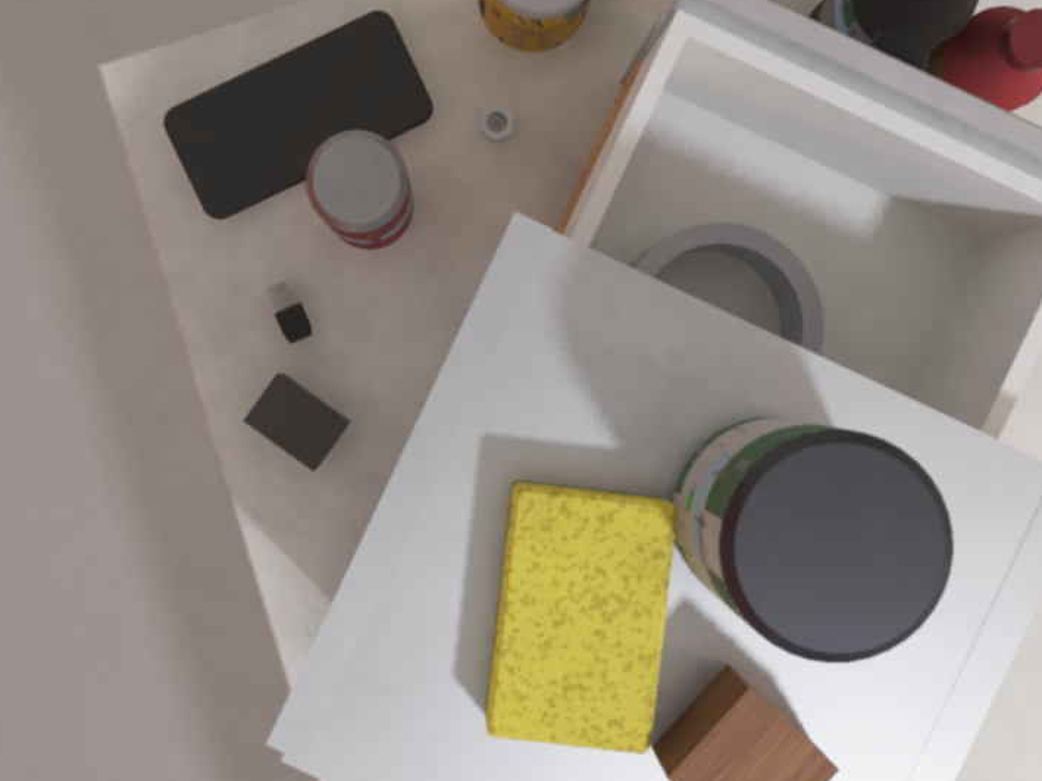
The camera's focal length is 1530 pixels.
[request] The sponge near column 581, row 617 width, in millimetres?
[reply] 61
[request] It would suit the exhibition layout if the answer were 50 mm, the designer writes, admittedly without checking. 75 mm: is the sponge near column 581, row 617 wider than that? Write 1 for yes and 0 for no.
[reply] 0
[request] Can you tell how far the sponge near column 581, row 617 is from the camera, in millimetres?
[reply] 559
